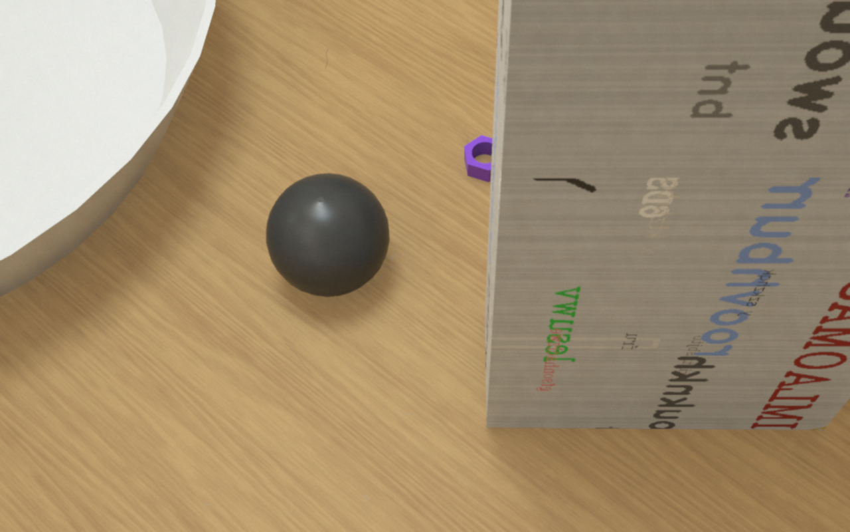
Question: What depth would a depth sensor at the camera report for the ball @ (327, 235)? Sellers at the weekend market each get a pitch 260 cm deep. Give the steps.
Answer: True size ≈ 3.6 cm
Opposite edges: (284, 191), (371, 278)
Apparent size = sqrt((371 - 284)^2 + (278 - 191)^2) = 123 px
Focal length ≈ 1000 px
Distance from the camera = focal length * true size / apparent size = 1000 * 3.6 / 123 = 29.3 cm
